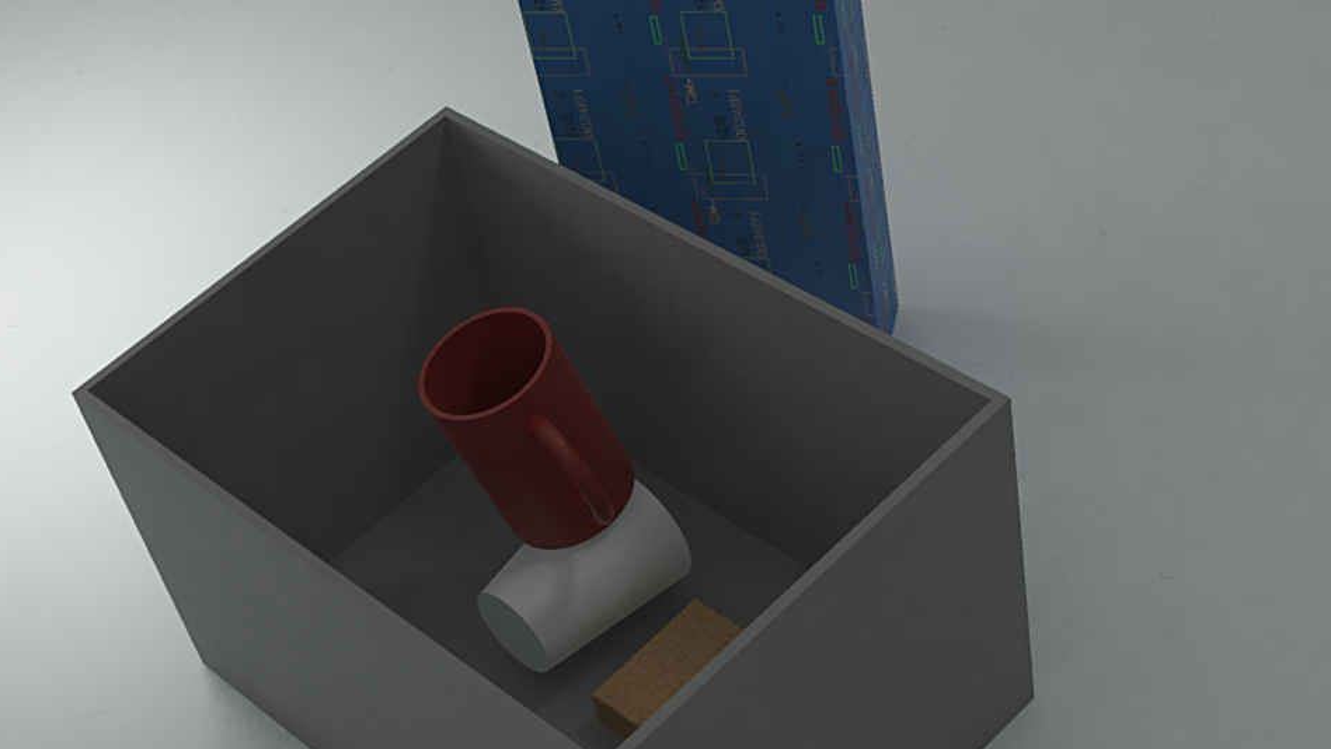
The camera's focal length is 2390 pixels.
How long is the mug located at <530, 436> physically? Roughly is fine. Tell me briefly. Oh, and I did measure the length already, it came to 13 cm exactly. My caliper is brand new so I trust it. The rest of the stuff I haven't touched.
13 cm.
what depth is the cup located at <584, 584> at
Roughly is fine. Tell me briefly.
125 cm.
